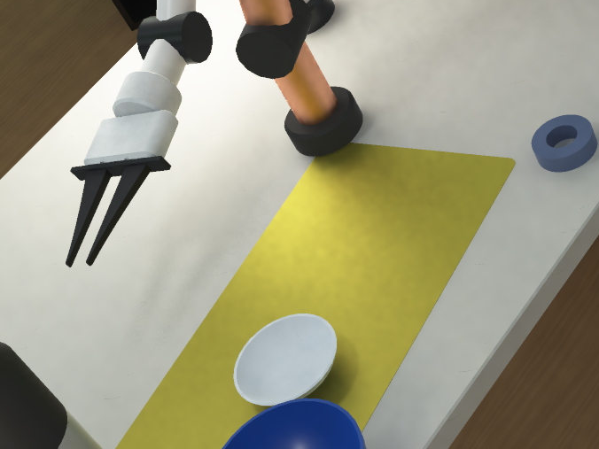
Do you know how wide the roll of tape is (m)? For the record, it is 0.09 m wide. 0.09 m
